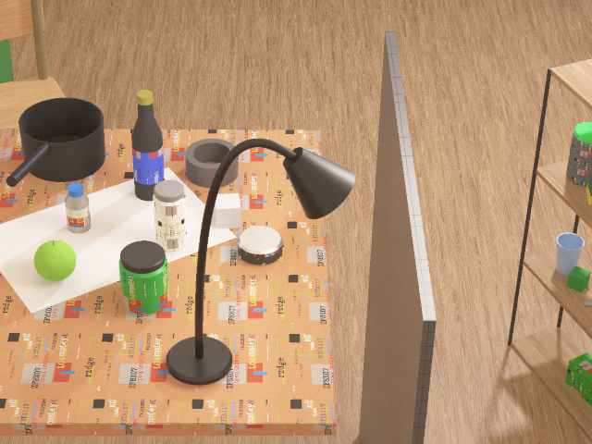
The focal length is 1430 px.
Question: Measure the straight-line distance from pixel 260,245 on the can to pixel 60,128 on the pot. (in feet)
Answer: About 1.9 ft.

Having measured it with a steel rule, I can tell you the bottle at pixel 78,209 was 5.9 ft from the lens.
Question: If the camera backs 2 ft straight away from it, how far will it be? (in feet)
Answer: 7.9 ft.

